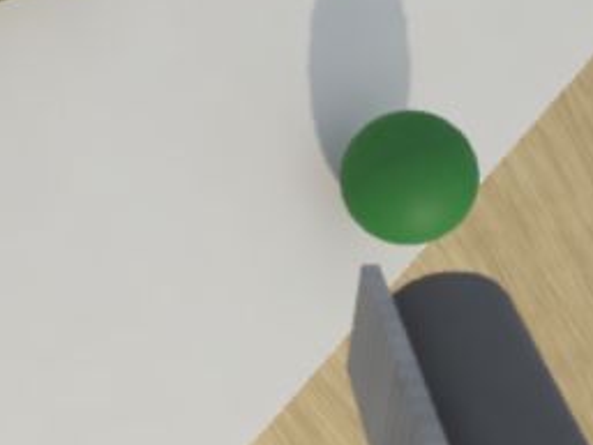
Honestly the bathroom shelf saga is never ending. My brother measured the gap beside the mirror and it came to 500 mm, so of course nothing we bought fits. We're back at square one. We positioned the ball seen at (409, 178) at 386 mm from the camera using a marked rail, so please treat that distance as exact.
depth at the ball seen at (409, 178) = 386 mm
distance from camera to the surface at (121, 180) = 365 mm
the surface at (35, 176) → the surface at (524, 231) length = 1197 mm
